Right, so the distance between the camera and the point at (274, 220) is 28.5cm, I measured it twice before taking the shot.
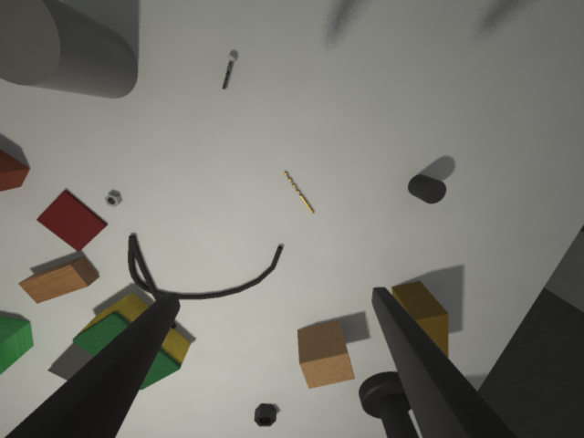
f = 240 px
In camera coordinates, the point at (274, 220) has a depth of 28.5cm.
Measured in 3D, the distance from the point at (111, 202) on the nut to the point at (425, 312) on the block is 37.7cm.
